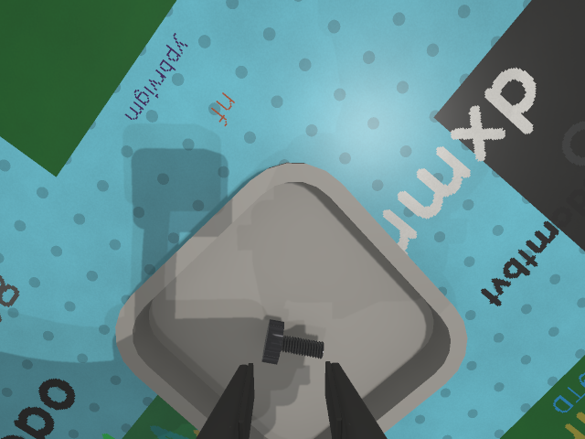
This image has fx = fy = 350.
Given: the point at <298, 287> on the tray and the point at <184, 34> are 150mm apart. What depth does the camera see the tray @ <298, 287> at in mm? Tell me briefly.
Depth: 202mm.
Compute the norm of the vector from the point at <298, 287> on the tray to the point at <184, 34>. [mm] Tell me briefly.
Based on your figure, 150mm.
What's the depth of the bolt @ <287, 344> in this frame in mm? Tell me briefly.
The depth is 193mm.
